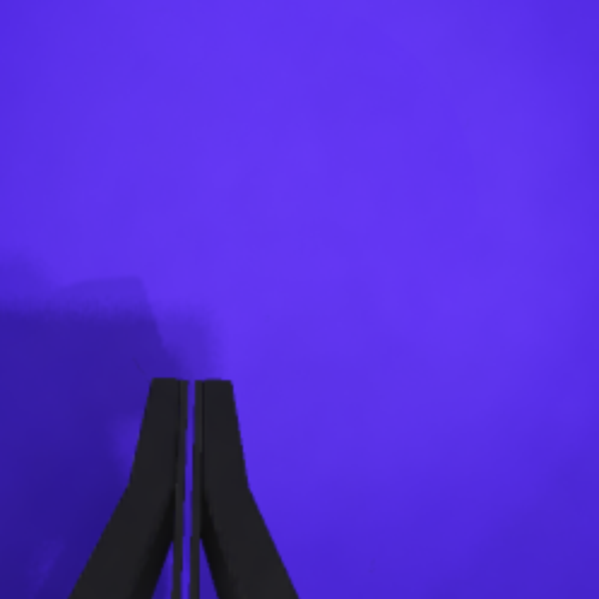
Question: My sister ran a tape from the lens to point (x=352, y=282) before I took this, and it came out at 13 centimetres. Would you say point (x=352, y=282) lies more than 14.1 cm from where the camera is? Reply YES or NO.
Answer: NO.

